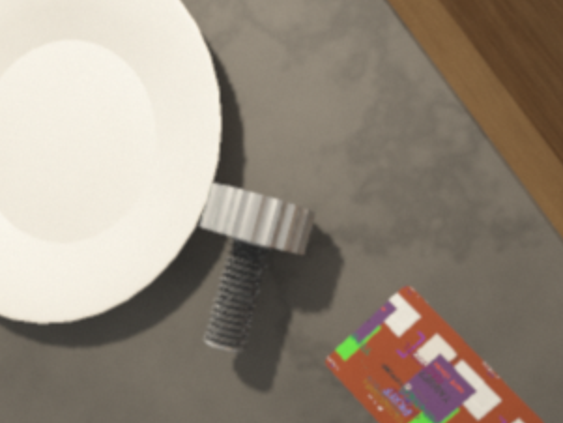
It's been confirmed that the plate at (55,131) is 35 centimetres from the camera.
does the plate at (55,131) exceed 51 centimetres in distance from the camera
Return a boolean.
False
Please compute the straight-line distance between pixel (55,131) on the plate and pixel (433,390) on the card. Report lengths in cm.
27
